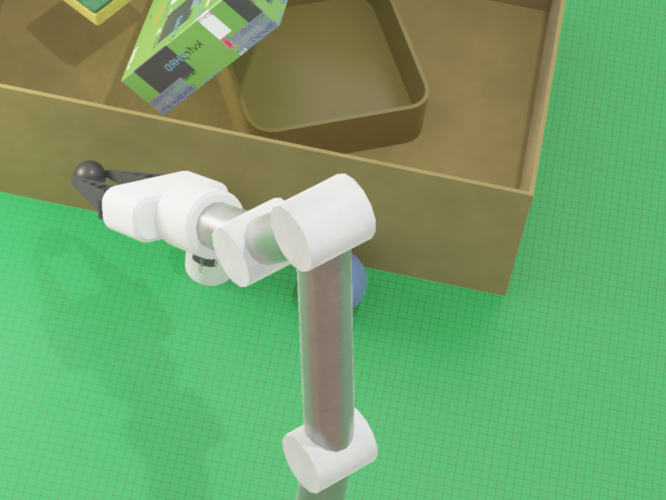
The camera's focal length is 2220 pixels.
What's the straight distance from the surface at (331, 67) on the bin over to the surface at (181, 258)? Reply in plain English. Straight-line distance, the surface at (331, 67) on the bin to the surface at (181, 258): 1 ft.
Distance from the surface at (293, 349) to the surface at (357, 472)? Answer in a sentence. The vector from the surface at (357, 472) to the surface at (293, 349) has a length of 0.5 ft.
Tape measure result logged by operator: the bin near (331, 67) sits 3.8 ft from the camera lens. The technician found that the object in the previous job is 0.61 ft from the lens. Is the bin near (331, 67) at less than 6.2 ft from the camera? Yep.
